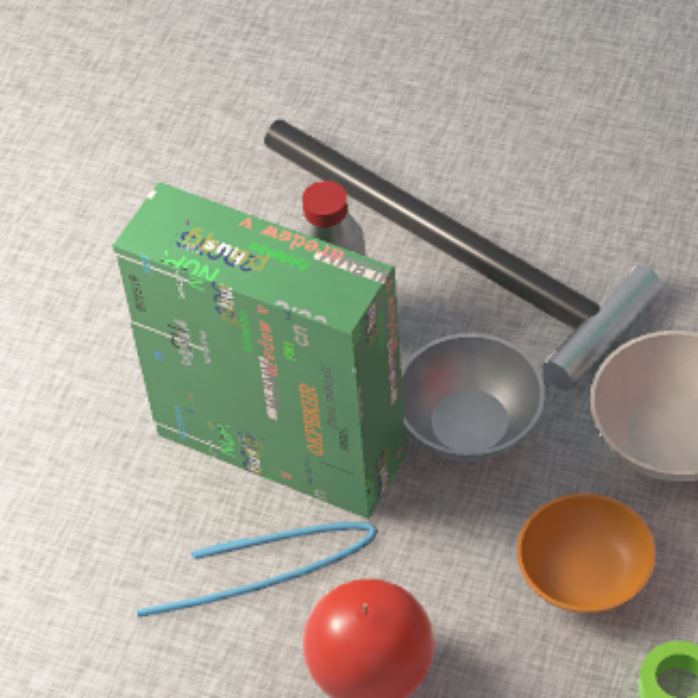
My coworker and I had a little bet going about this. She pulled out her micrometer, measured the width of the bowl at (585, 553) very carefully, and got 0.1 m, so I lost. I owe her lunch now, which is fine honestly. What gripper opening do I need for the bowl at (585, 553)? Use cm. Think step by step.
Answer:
Actual span = 10.0 cm (your figure)
Answer: 10.0 cm
